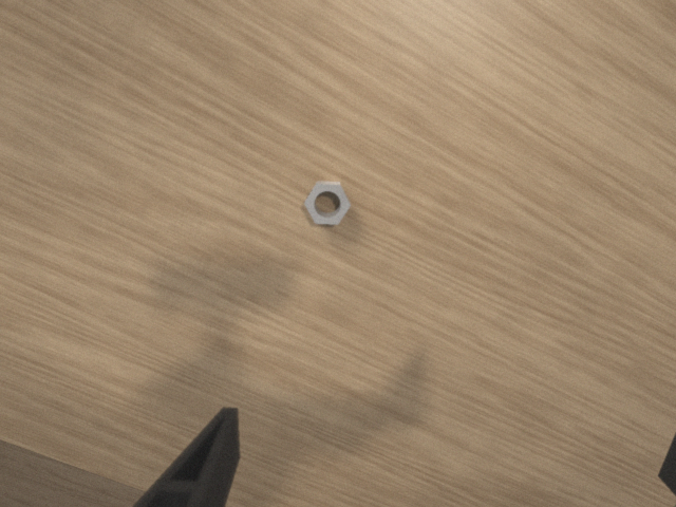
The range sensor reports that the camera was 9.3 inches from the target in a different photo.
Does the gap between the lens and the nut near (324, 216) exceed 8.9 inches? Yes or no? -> No
